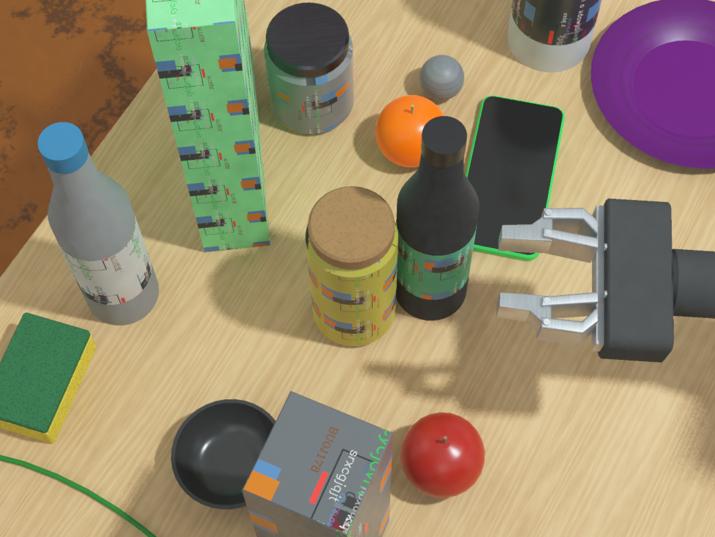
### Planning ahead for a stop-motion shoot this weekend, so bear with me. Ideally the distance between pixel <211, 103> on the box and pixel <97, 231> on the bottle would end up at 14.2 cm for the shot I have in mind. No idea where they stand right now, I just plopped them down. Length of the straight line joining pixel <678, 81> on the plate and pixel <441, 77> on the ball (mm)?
Around 217 mm, point to point.

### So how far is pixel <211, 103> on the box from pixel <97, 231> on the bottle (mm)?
Close to 125 mm.

